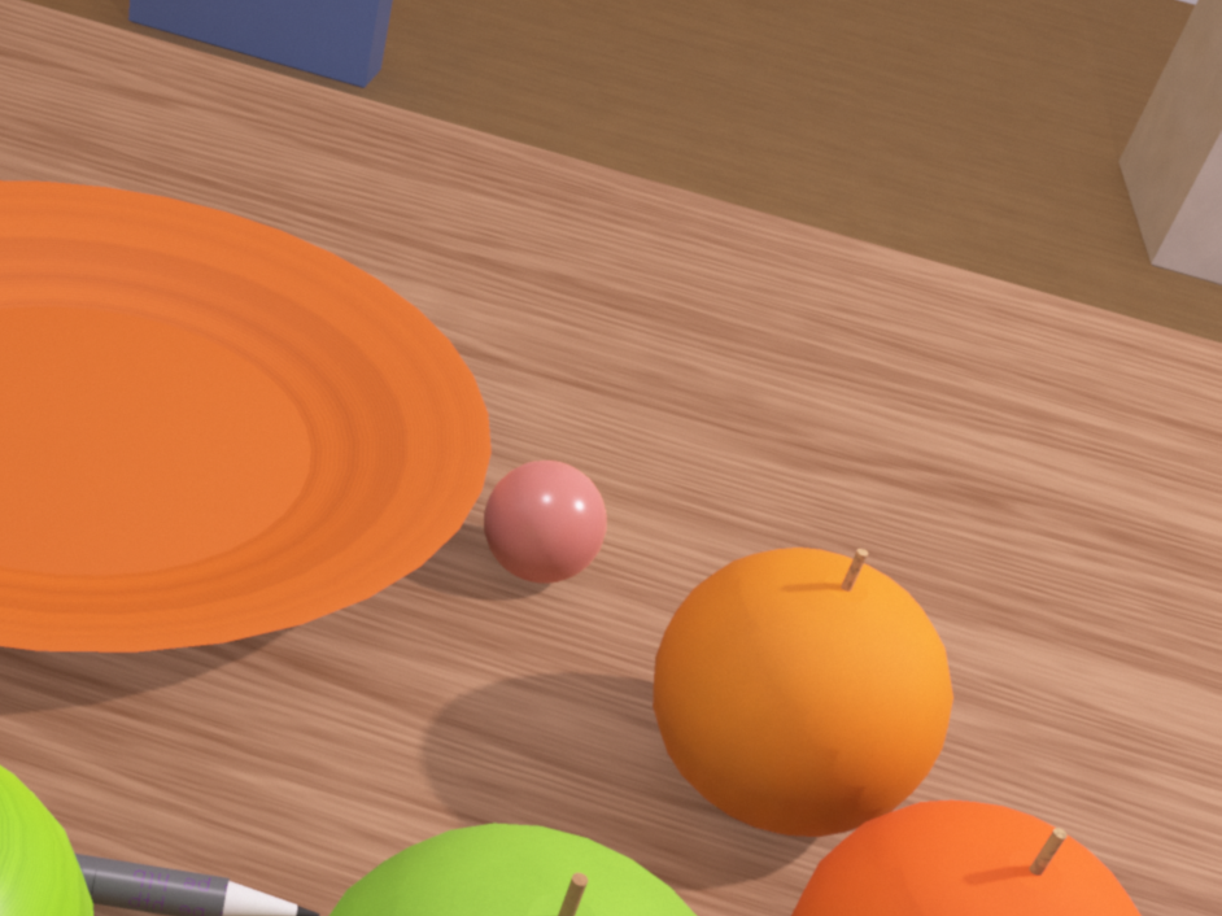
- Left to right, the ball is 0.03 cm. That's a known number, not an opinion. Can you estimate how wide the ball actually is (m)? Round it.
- That 0.03 cm doesn't fit this picture. I'd estimate 0.03 m.
